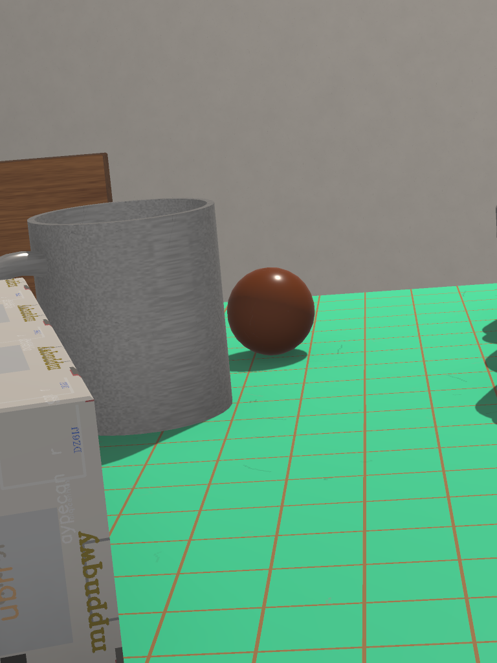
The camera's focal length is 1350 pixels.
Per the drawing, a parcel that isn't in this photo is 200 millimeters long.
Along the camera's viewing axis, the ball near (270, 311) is 638 millimeters out.
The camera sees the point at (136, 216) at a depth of 600 millimeters.
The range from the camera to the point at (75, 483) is 320 millimeters.
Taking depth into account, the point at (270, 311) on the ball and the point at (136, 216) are 82 millimeters apart.
